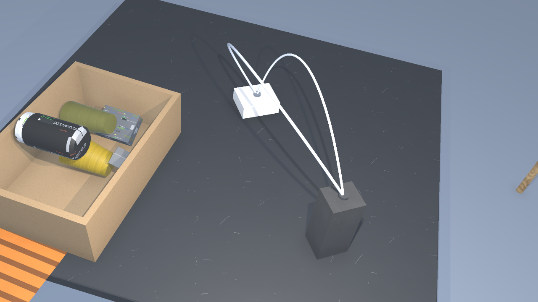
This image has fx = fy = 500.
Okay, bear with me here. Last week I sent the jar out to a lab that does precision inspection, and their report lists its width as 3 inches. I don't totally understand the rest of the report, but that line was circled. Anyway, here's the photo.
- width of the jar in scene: 3 inches
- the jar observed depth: 43.3 inches
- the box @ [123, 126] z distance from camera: 51.7 inches
